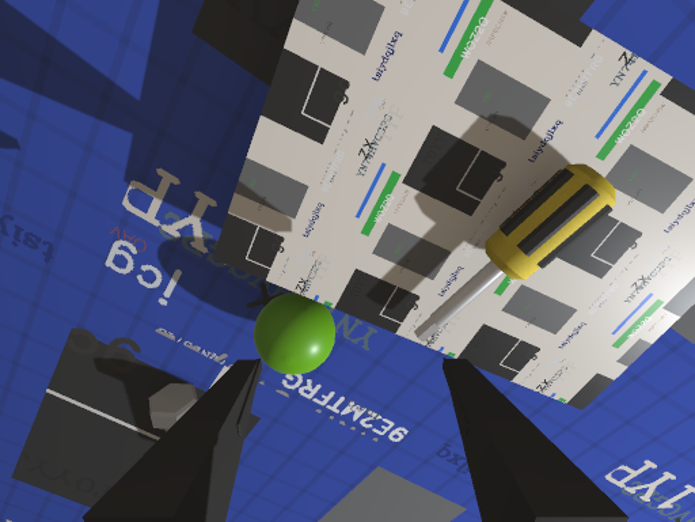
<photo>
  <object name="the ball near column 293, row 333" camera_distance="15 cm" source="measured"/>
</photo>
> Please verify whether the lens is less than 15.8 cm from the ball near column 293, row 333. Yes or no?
Yes
